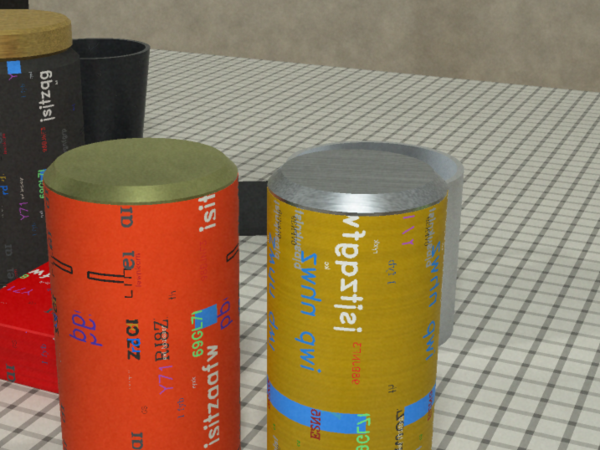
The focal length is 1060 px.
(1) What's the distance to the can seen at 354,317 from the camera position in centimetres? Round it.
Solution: Around 30 cm
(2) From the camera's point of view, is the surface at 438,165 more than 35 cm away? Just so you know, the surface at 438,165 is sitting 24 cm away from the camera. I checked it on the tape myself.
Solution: No
